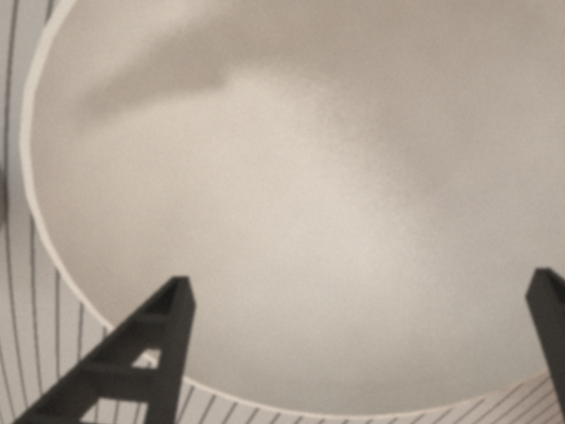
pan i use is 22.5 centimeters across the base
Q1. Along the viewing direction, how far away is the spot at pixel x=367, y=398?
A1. 20 centimeters

